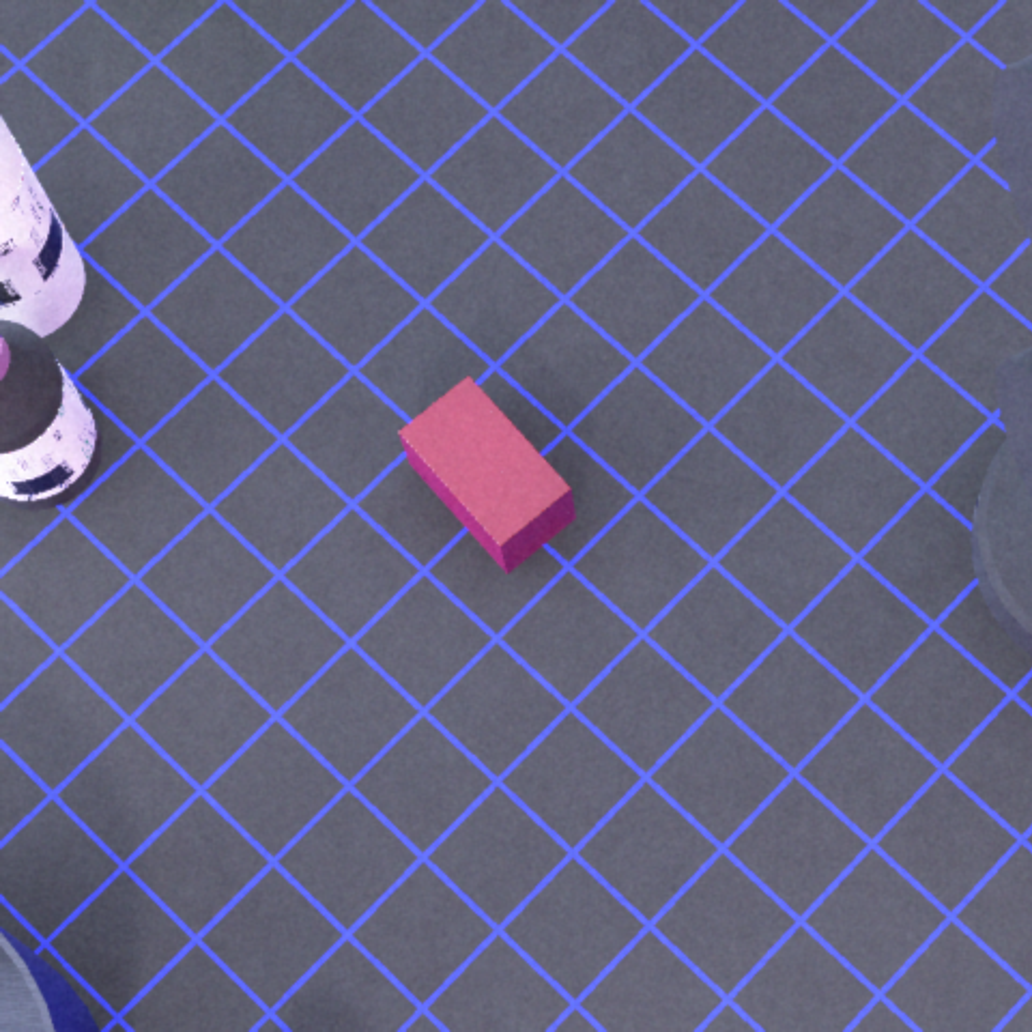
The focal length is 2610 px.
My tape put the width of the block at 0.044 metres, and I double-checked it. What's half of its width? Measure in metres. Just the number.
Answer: 0.022
